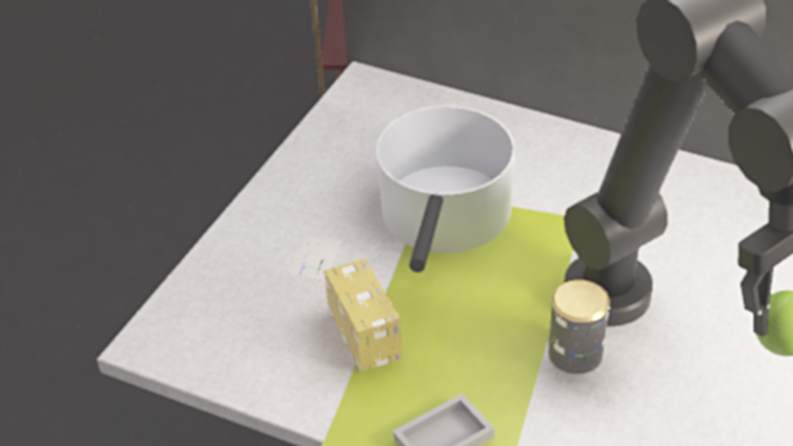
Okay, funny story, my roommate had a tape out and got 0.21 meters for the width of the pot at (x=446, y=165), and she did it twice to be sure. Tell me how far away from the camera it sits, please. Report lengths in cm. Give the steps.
Actual size = 21.0 cm (your figure)
Edge pixels: (381, 194), (512, 180)
Size in pixels = sqrt((512 - 381)^2 + (194 - 180)^2) = 132 px
Focal length ≈ 1290 px
Distance = focal length * actual size / size in pixels = 1290 * 21.0 / 132 = 205.2 cm
